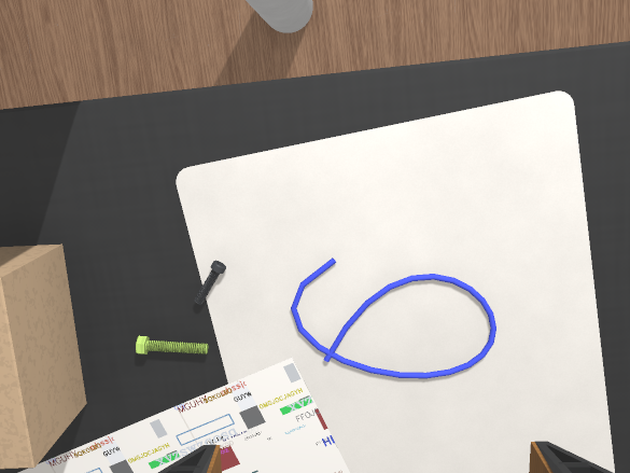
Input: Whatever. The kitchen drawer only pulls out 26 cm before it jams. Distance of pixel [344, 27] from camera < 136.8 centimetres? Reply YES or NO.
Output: YES.
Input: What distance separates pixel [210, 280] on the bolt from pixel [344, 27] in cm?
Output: 85.2 centimetres.
